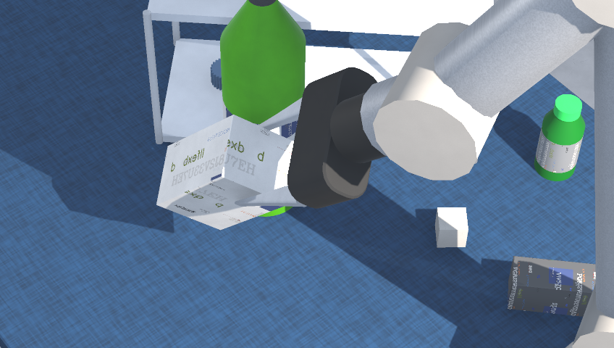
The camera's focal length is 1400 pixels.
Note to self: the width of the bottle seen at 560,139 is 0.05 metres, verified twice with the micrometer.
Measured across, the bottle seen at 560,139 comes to 0.05 metres.
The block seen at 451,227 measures 0.04 metres across.
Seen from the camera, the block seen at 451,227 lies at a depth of 1.64 metres.
